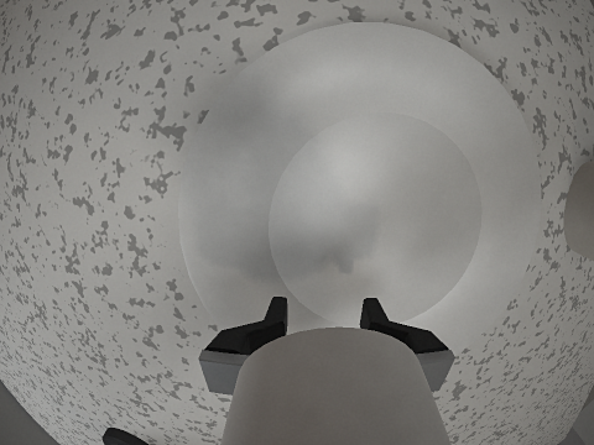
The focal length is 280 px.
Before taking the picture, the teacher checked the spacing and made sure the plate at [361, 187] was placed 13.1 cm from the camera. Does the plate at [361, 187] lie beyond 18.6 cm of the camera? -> No.
